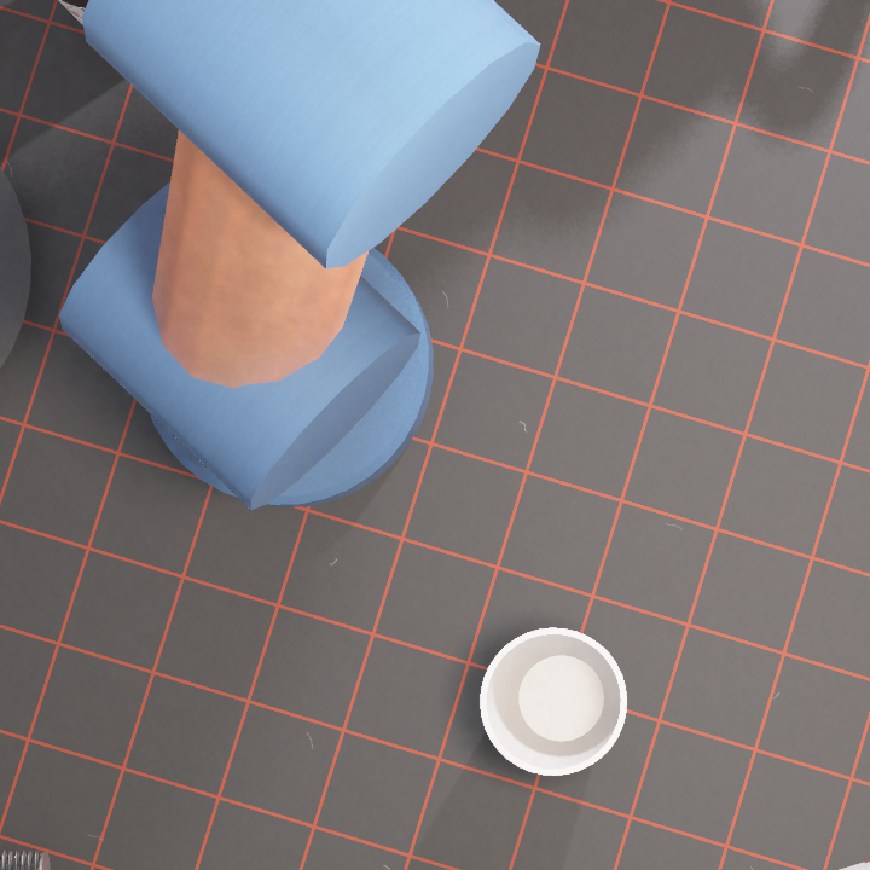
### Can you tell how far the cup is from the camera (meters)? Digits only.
1.44

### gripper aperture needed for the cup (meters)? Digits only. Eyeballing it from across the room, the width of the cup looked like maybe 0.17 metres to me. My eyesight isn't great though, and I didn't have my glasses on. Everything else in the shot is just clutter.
0.07

